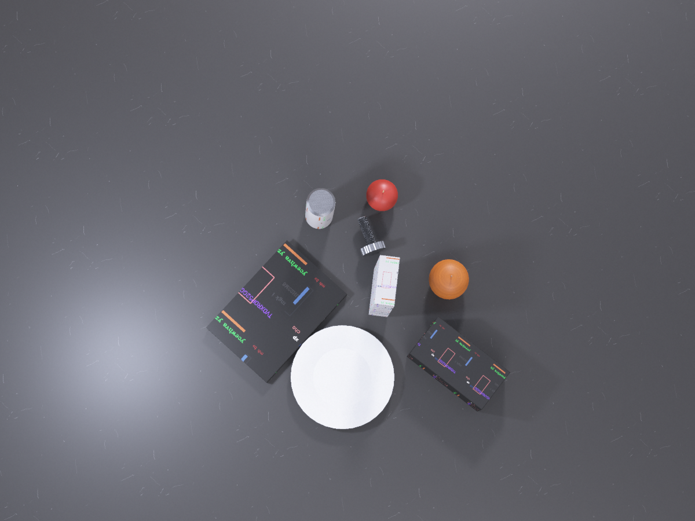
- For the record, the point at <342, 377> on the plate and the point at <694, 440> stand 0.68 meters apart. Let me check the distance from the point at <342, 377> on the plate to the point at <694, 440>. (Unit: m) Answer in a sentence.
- I get 0.68 meters.
